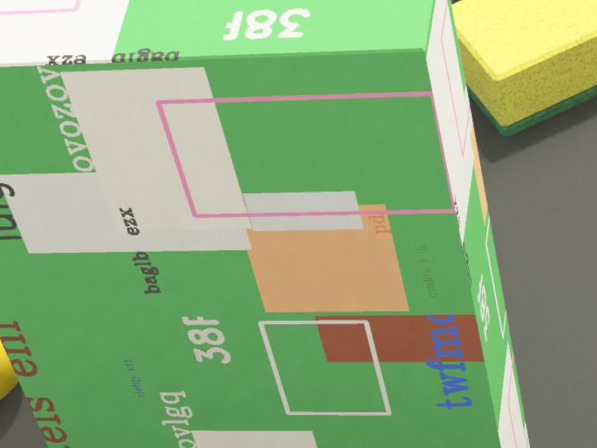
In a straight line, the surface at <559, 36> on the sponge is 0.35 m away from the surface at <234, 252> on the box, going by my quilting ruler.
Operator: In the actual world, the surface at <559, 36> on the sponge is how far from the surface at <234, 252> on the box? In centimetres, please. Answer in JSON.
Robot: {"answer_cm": 35}
